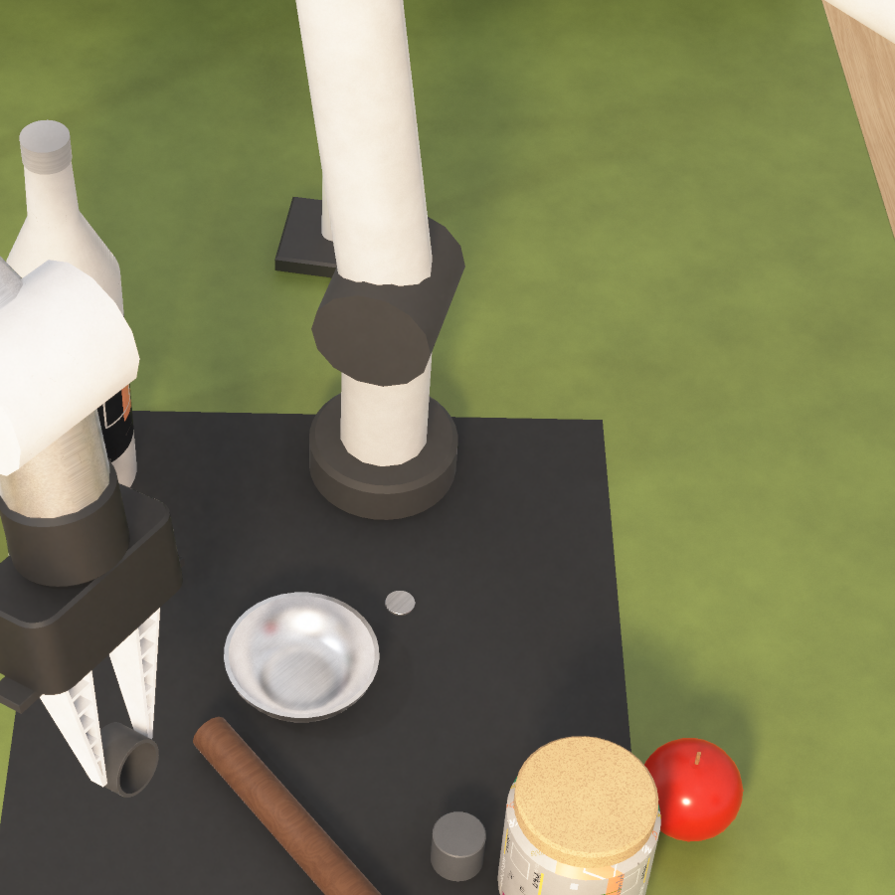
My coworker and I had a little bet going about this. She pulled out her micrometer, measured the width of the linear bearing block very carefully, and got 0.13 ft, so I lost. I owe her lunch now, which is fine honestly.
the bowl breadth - 0.3 ft
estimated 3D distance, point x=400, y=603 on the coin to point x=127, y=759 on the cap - 1 ft
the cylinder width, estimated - 0.1 ft
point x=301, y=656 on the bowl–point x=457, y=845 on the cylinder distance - 0.6 ft
